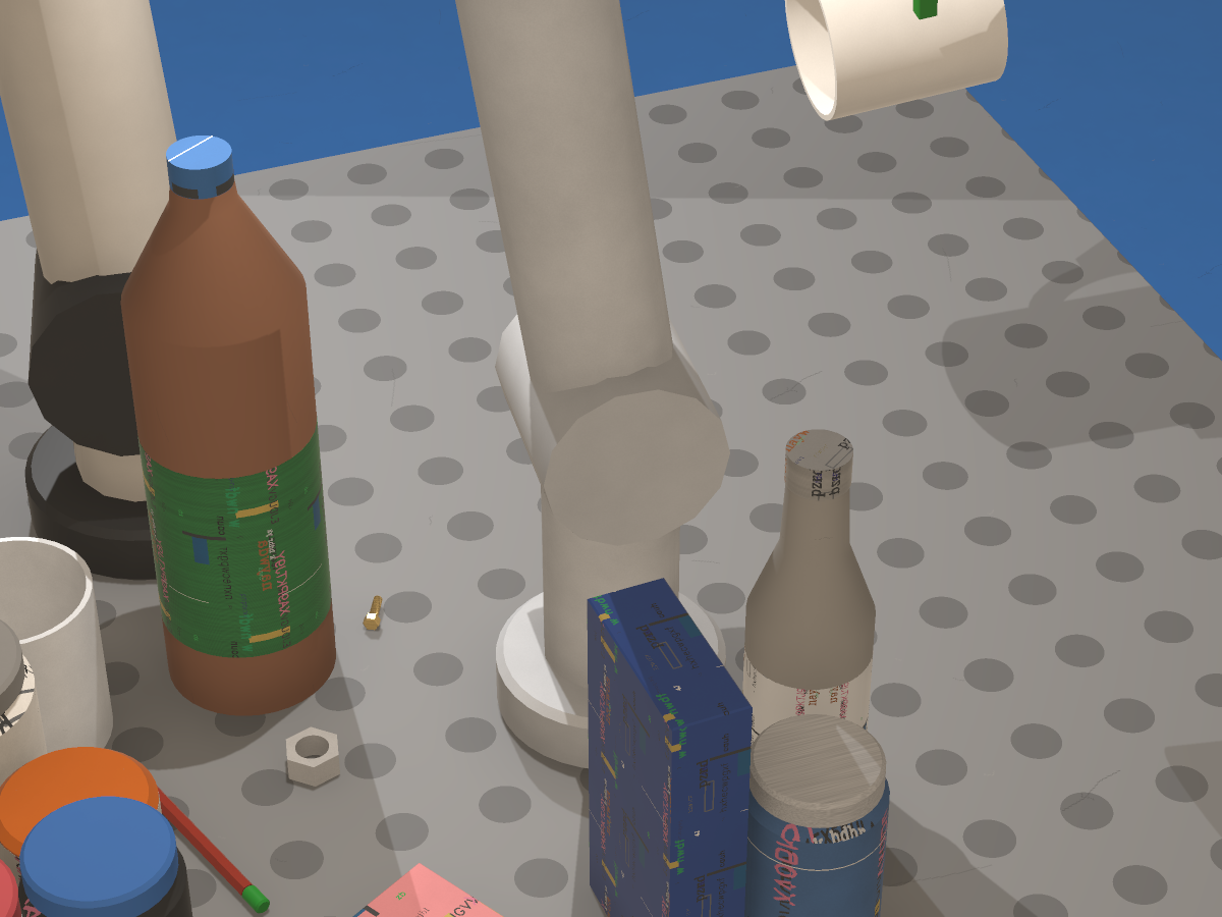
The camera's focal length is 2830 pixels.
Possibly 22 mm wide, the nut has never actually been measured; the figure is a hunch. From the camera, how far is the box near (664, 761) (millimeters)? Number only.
1200
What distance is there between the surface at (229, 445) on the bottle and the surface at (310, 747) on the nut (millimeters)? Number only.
174
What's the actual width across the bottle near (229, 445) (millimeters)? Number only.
86
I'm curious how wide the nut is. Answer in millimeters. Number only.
26
